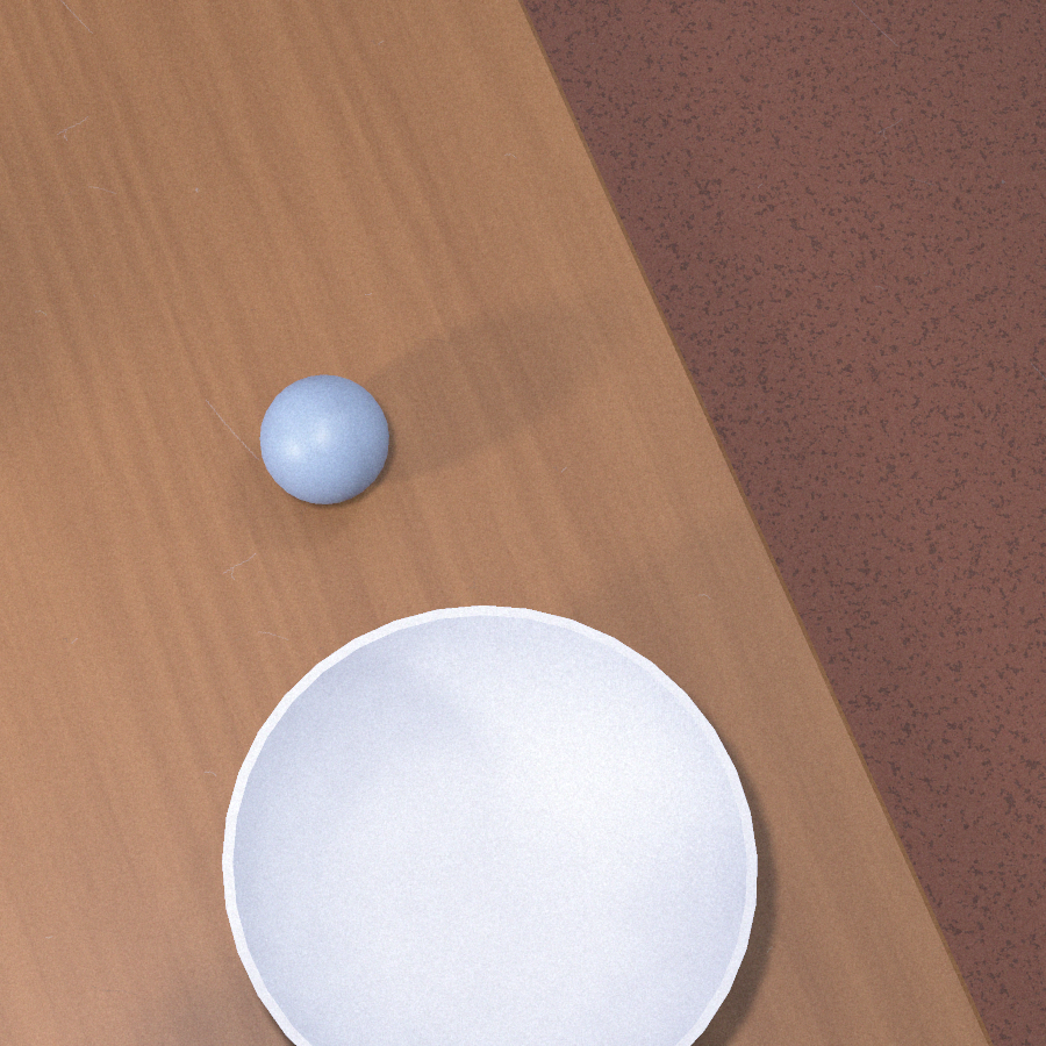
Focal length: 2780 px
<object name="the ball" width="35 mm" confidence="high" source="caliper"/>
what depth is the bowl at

746 mm.

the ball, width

35 mm

